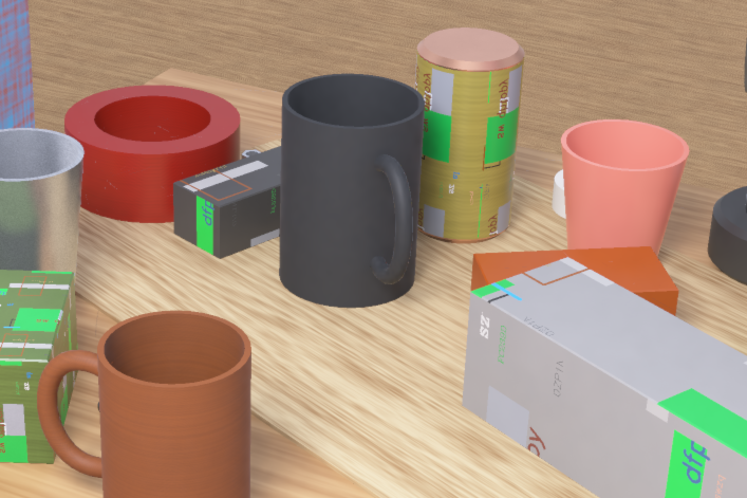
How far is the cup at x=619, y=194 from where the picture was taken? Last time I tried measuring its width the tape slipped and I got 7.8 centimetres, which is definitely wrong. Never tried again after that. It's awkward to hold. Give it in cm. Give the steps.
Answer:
Real size: about 6.8 cm
Endpoints: (563, 181), (676, 191)
Size in pixels = sqrt((676 - 563)^2 + (191 - 181)^2) = 113 px
Focal length: about 1850 px
Distance from the camera = focal length * real size / size in pixels = 1850 * 6.8 / 113 = 111.3 cm
